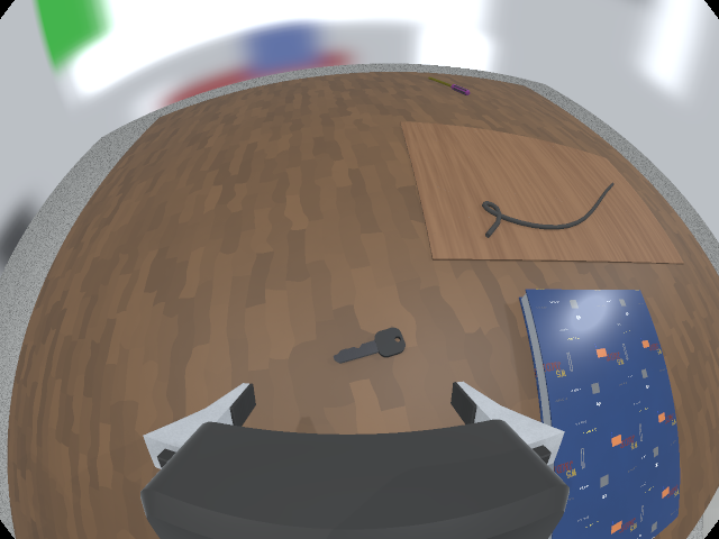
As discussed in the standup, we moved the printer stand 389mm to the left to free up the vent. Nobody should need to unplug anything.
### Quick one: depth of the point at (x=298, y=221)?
Looks like 247mm.

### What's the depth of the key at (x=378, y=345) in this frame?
It's 171mm away.

